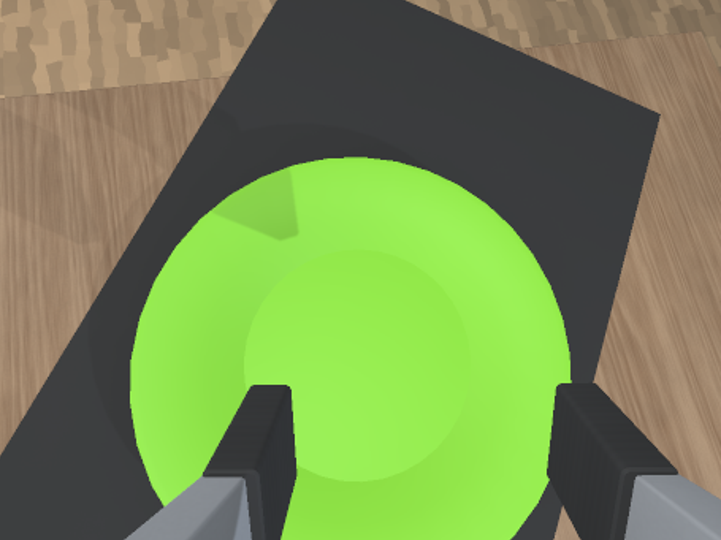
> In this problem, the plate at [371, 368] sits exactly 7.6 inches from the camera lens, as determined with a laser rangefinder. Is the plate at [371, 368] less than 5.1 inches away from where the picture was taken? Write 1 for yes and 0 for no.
0
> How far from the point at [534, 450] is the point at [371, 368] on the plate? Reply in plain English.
The straight-line distance between the point at [371, 368] on the plate and the point at [534, 450] is 3 inches.
